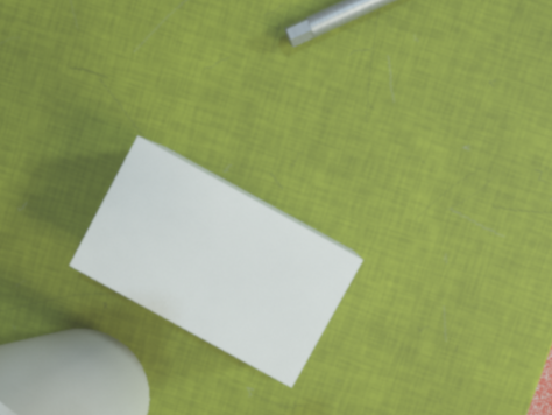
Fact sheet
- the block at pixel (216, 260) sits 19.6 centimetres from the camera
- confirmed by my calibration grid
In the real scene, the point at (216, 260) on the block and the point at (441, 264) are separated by 10.2 centimetres, point to point.
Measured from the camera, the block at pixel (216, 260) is 19.6 centimetres away.
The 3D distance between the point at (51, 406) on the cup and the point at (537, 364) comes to 19.7 centimetres.
